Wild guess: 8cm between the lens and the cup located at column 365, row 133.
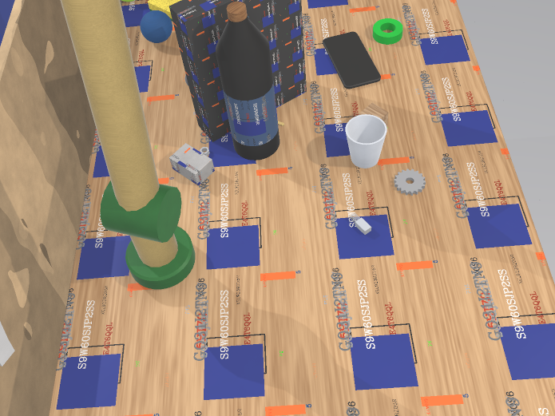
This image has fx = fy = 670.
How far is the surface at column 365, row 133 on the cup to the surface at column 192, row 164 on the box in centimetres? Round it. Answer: 32cm.
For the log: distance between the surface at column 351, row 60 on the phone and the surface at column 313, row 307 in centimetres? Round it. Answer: 56cm.
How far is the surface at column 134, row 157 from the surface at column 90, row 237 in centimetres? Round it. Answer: 33cm.
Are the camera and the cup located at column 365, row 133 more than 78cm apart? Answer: Yes.
